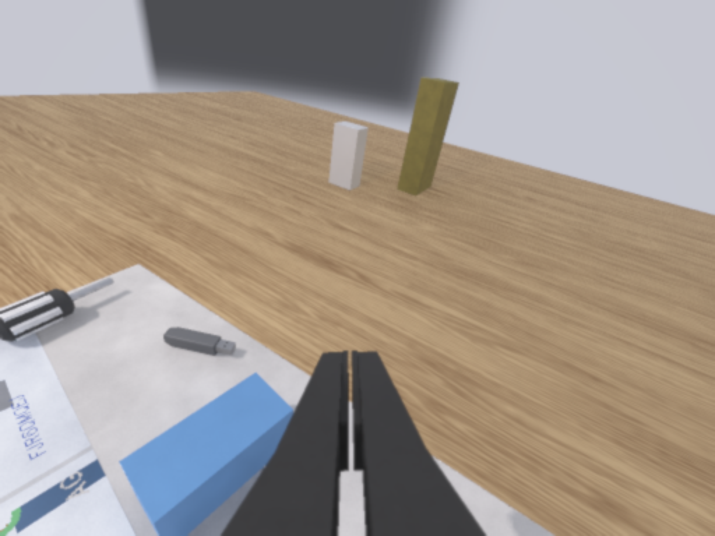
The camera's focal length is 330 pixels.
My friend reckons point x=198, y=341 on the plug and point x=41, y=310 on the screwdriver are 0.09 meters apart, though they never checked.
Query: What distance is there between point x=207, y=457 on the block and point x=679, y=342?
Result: 1.909 meters
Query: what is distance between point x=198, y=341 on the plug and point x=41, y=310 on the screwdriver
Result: 0.112 meters
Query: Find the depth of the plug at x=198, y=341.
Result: 0.247 meters
